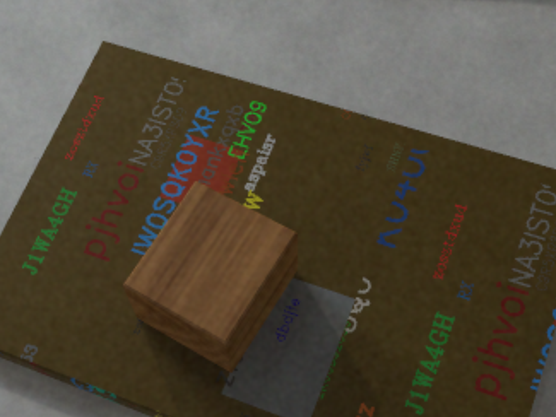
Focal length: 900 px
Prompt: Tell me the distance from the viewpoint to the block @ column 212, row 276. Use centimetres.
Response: 30.2 centimetres.

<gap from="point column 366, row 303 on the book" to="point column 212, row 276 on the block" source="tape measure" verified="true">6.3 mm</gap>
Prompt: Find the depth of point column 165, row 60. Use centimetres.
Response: 38.3 centimetres.

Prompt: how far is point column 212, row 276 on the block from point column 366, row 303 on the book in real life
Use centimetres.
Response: It looks closer to 6.3 centimetres, so I'd double-check that 6.3 mm.

